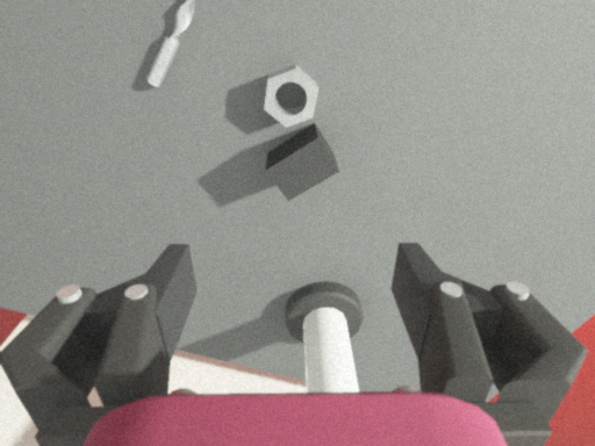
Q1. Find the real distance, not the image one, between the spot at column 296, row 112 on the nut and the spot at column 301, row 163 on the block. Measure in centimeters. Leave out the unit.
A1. 4

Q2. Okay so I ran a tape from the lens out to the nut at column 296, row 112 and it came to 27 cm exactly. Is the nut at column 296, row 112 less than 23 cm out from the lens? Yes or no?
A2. No.

